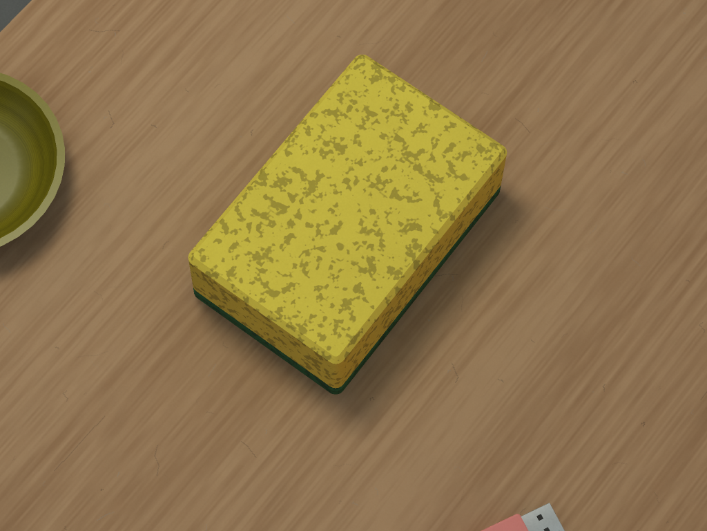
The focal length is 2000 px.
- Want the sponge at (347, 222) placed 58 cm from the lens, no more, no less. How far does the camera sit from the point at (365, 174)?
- approximately 71.8 cm
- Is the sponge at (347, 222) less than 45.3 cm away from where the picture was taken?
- no
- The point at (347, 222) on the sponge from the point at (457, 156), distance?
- approximately 4.8 cm
